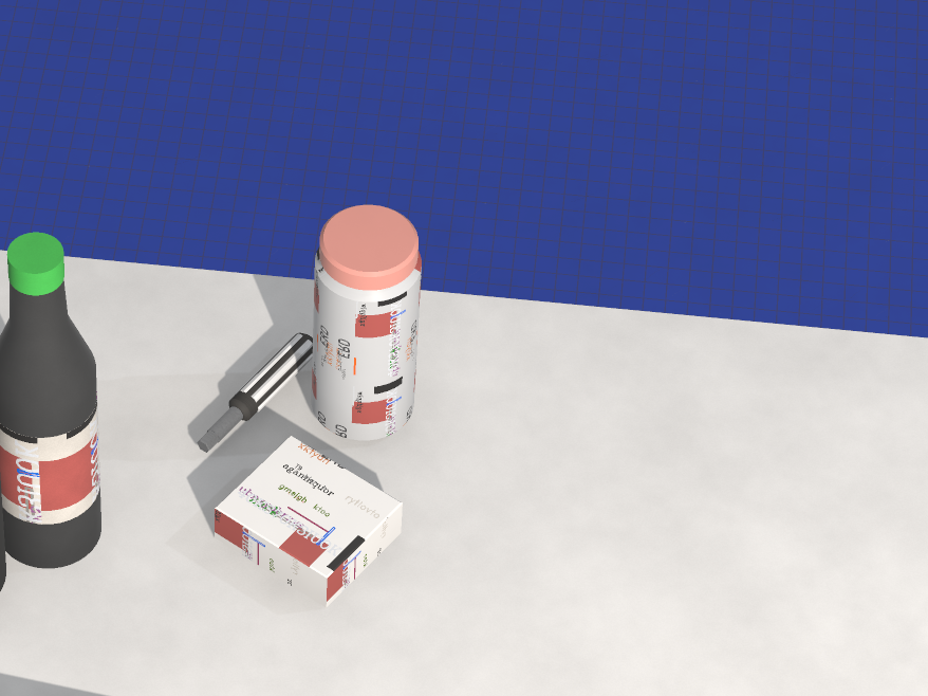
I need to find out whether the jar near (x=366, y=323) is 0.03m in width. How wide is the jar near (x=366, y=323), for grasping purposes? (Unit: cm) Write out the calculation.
Distance ≈ 230.3 cm
Opposite edges: (313, 321), (417, 323)
Size in pixels = √((417 - 313)² + (323 - 321)²) = 104 px
Focal length ≈ 4060 px
Real size = distance · size in pixels / focal length = 230.3 · 104 / 4060 = 5.9 cm
